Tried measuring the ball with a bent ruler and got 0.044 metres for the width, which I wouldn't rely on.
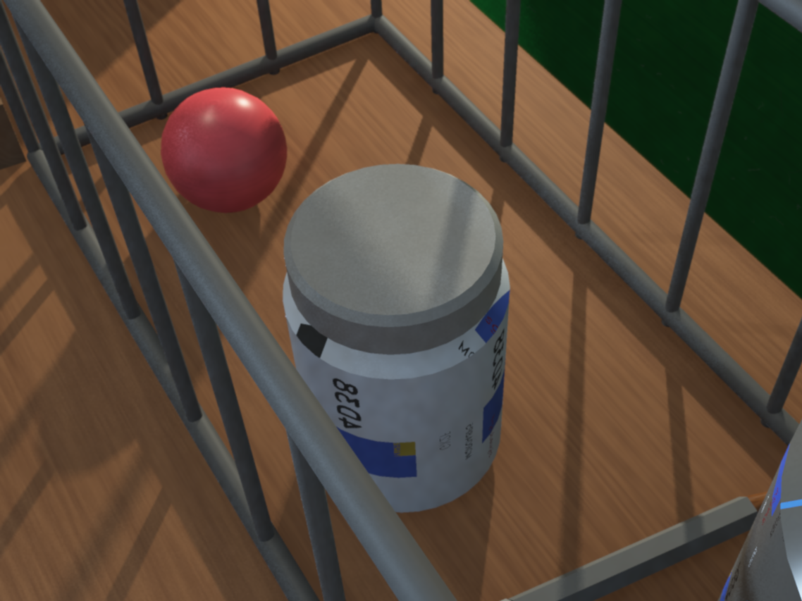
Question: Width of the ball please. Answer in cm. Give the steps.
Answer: Distance from the camera ~ 38.4 cm
Opposite edges: (161, 150), (286, 150)
Size in the image = 286 - 161 = 125 px
Focal length ~ 1080 px
Physical size = distance from the camera * size in the image / focal length = 38.4 * 125 / 1080 = 4.4 cm
